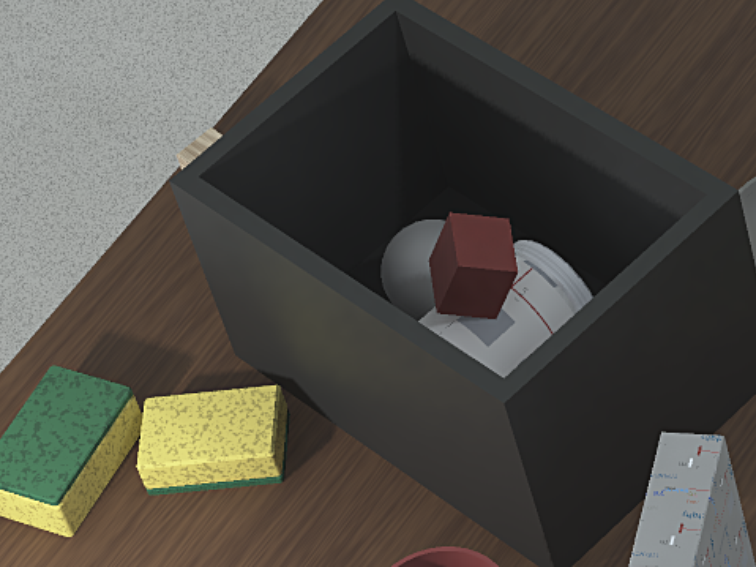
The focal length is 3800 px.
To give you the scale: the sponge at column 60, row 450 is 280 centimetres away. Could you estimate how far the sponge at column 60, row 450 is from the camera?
280 centimetres
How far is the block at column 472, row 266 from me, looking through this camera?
268 centimetres
